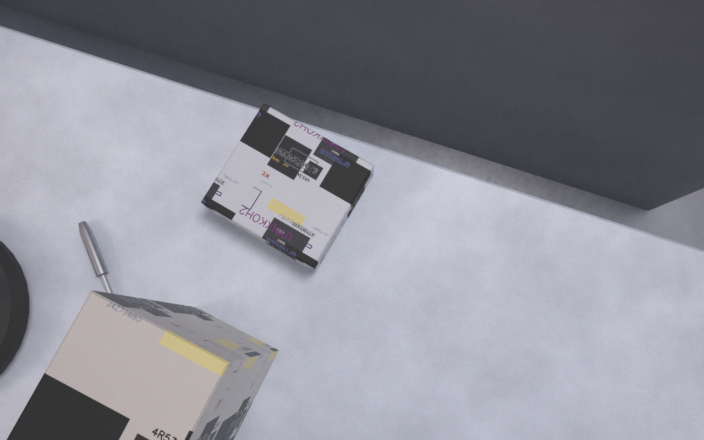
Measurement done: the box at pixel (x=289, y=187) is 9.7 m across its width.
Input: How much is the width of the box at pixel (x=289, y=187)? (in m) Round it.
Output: It looks closer to 0.08 m, so I'd double-check that 9.7 m.
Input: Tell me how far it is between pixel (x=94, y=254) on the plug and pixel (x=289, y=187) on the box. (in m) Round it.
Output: 0.13 m
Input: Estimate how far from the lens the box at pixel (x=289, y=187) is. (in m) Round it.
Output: 0.4 m
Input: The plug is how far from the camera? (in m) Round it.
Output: 0.41 m
